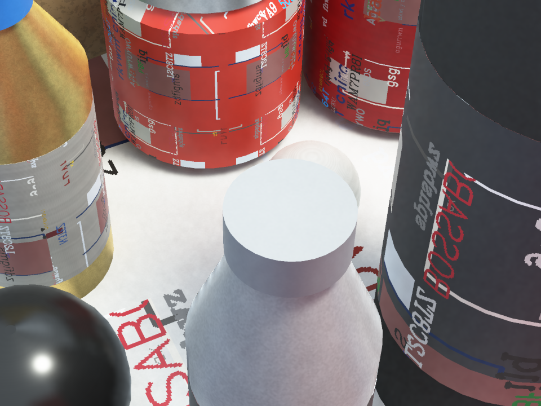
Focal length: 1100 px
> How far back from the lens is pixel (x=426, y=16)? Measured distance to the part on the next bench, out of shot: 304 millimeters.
275 millimeters
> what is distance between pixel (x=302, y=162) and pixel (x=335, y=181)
9 millimeters
